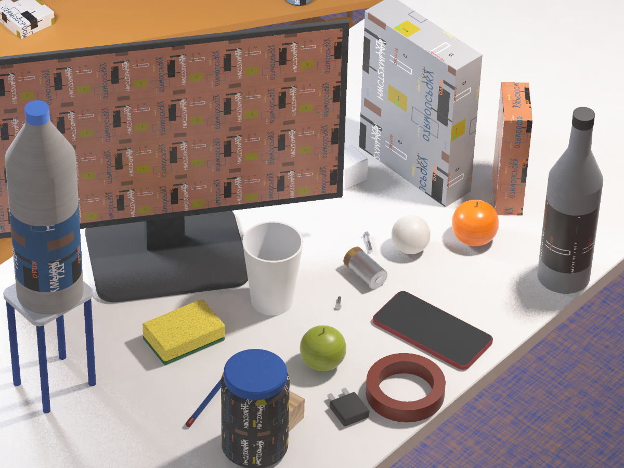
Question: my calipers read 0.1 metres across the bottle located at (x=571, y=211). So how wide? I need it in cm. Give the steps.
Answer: Actual size ~ 10.0 cm, as given
No estimate is needed, so the answer is 10.0 cm.
